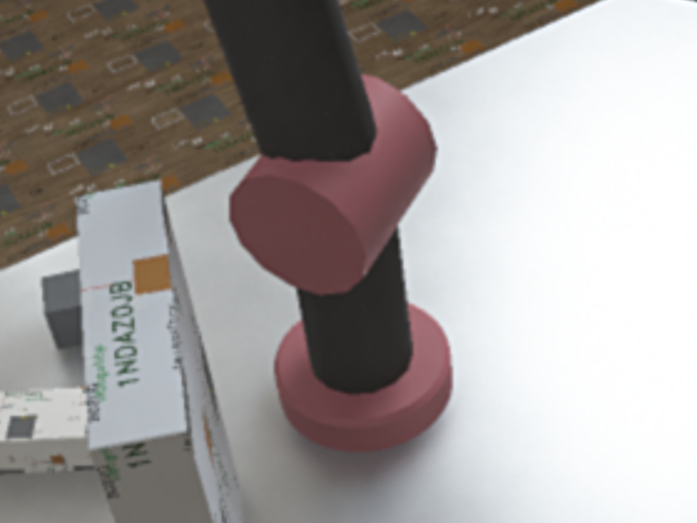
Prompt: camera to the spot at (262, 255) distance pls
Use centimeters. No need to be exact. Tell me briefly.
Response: The scene depth at the spot at (262, 255) is 100 centimeters.

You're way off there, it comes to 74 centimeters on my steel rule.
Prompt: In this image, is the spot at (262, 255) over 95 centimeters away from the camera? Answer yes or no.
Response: no

